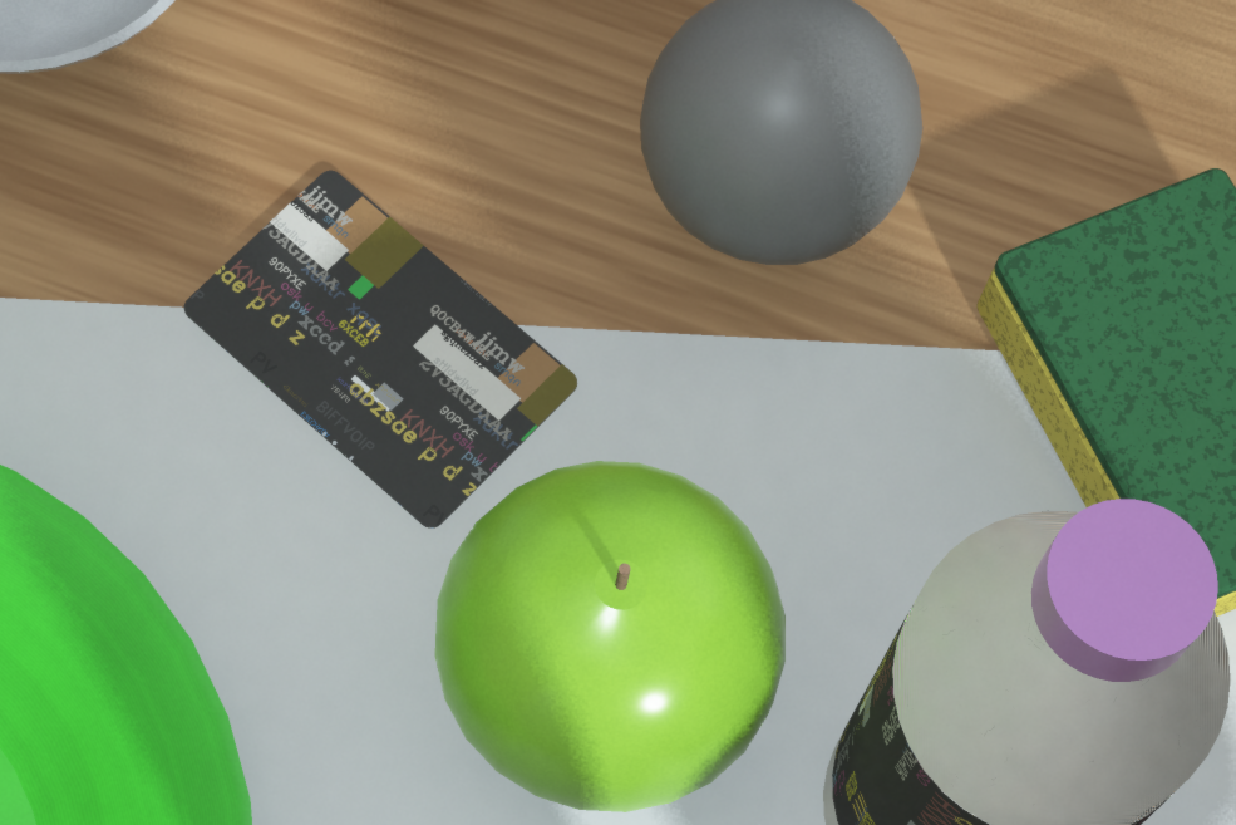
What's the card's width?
That'd be about 5.4 centimetres.
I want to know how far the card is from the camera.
67 centimetres.
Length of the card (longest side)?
It's about 8.6 centimetres long.
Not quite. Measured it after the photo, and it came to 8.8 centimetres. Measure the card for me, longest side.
According to the information above, 8.8 centimetres.
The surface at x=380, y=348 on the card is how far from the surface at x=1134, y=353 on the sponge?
It comes to 18.5 centimetres.
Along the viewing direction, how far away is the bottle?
51.4 centimetres from the camera.
